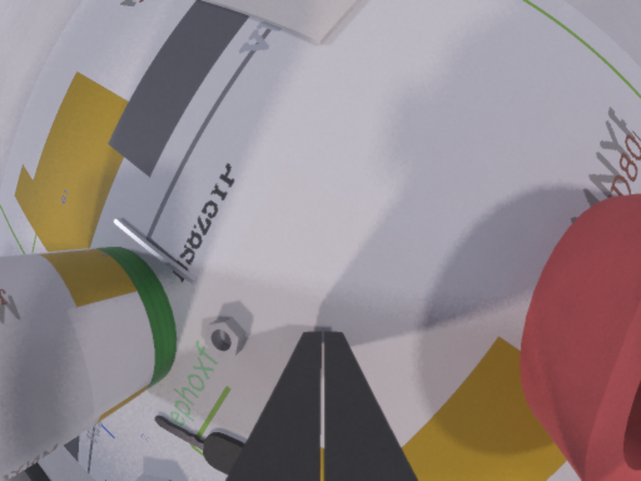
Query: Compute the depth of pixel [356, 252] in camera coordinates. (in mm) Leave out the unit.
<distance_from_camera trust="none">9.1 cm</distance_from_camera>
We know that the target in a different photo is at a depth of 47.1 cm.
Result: 96
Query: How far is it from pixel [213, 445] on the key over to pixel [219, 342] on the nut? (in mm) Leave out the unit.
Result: 54
